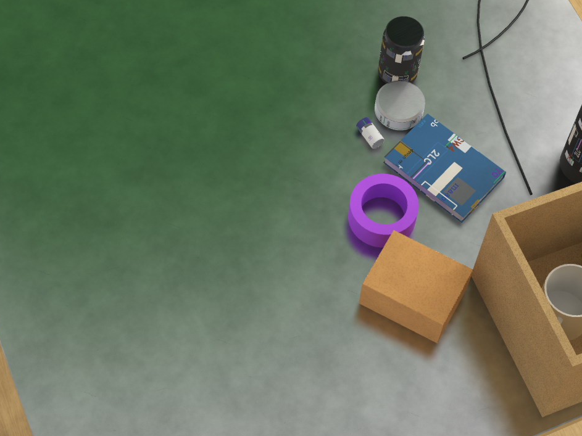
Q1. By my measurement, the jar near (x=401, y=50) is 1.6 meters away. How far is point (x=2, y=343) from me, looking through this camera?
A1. about 1.5 meters

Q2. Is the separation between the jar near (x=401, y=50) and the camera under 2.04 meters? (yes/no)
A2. yes

